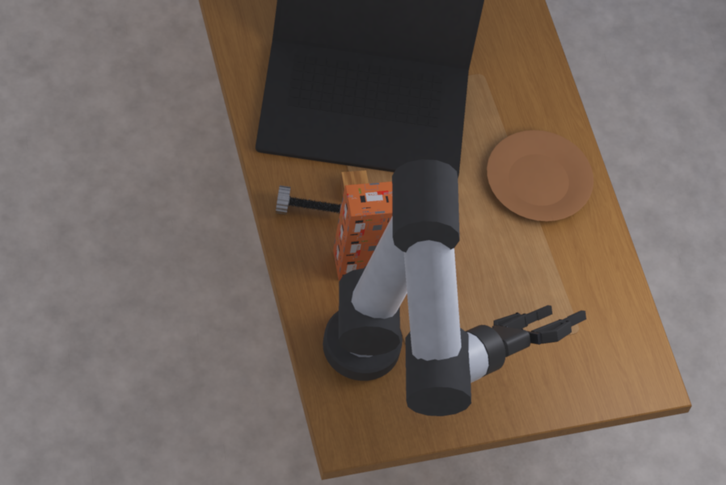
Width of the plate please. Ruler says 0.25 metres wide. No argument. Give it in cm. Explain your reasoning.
Physical span: about 25.0 cm (from the question)
There's nothing to calculate: the width is 25.0 cm.
